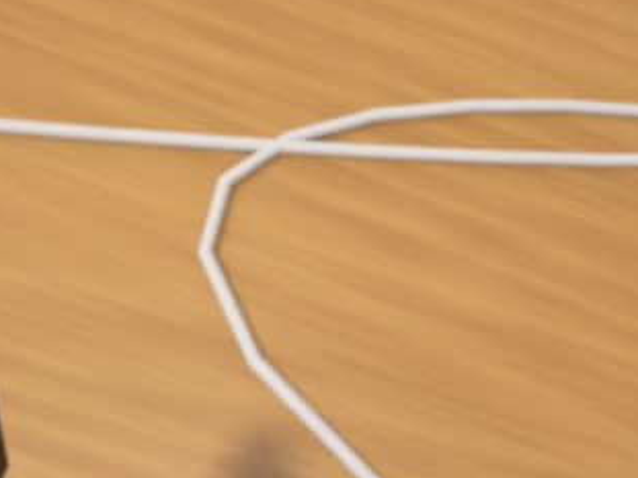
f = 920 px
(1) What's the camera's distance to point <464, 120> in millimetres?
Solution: 241mm
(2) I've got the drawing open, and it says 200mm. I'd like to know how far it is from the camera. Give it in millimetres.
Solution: 200mm
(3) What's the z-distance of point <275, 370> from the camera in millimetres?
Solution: 169mm
